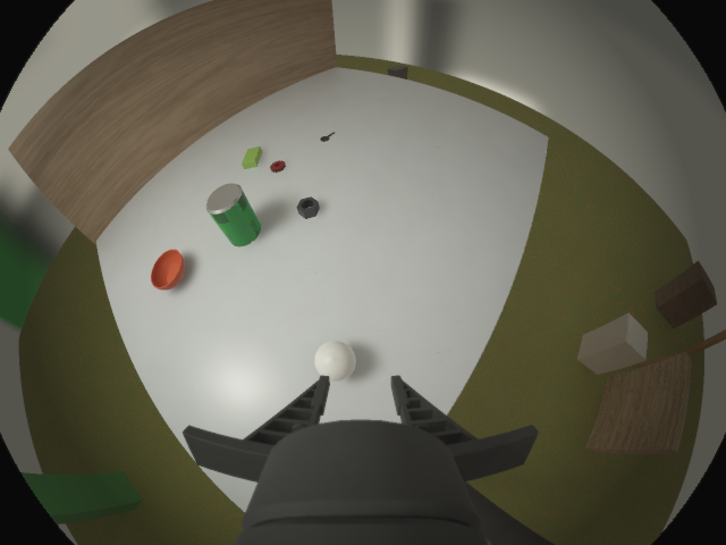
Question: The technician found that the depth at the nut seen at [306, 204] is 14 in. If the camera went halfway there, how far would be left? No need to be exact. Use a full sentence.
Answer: Going by the figure you gave, it's 7 in.

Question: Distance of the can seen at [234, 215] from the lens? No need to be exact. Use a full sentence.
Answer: In camera coordinates, the can seen at [234, 215] has a depth of 11 in.

